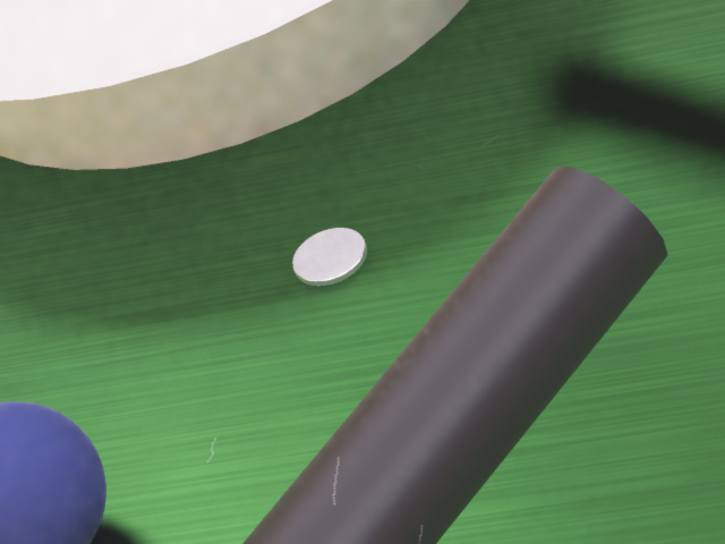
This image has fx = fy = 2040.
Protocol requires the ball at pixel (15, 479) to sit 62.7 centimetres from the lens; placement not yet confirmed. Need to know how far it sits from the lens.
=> 42.9 centimetres
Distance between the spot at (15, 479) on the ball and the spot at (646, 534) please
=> 13.2 centimetres
